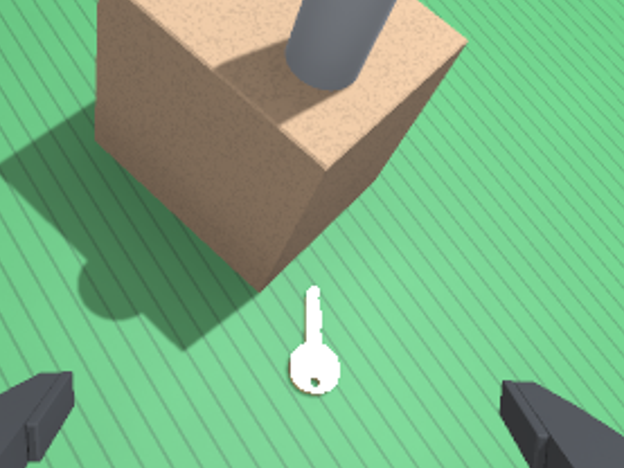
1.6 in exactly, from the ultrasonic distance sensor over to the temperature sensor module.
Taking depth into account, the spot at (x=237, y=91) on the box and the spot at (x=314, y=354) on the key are 4 in apart.
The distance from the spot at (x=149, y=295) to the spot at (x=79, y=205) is 2 in.
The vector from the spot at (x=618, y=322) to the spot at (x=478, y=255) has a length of 3 in.
